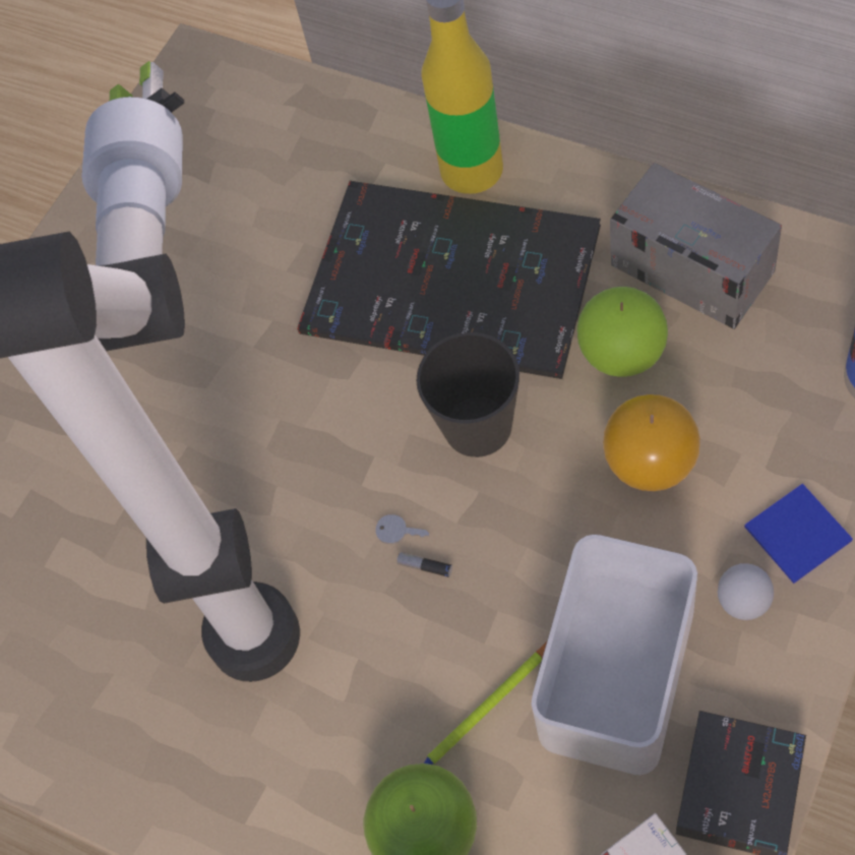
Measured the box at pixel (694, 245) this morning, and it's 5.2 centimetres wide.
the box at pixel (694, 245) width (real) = 5.2 centimetres
